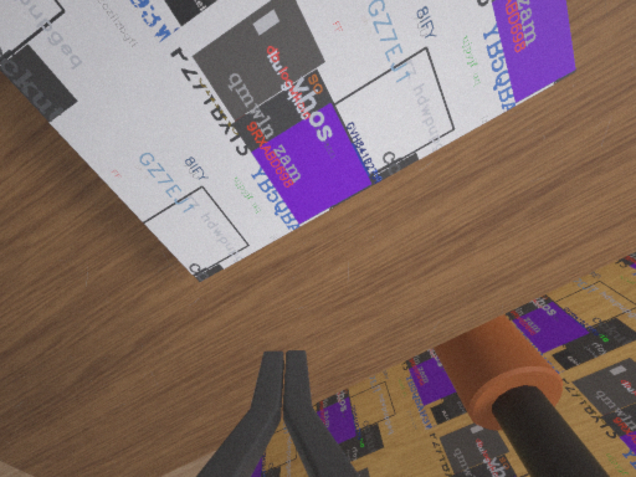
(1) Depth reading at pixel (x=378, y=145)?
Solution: 0.159m or so.
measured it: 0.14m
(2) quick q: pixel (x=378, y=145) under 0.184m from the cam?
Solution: yes
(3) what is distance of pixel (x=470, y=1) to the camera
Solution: That's 0.118m.
